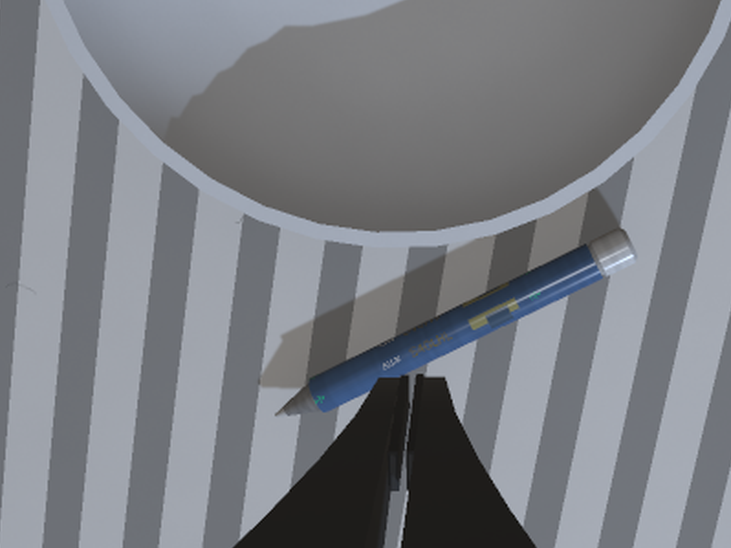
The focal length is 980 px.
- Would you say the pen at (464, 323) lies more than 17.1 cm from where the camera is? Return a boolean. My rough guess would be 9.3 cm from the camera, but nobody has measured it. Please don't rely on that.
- true
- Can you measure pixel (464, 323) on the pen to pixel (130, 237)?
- approx. 7.6 cm
